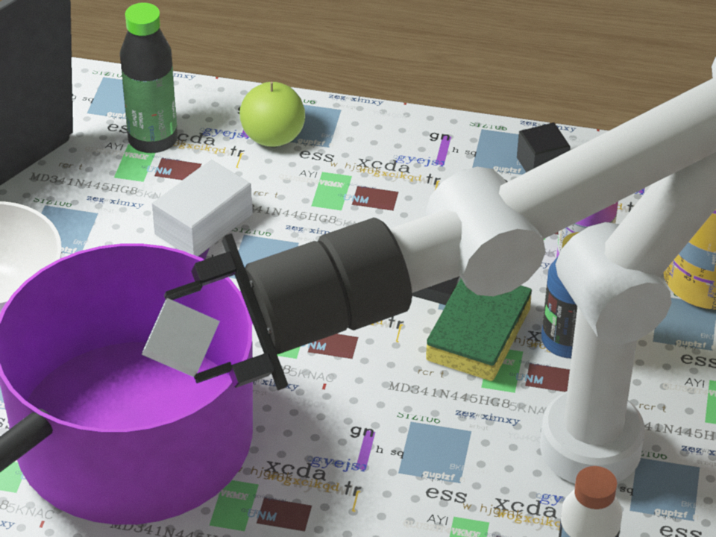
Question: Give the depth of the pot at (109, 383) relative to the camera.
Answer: 169 cm

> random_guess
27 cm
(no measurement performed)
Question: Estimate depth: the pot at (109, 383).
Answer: 169 cm

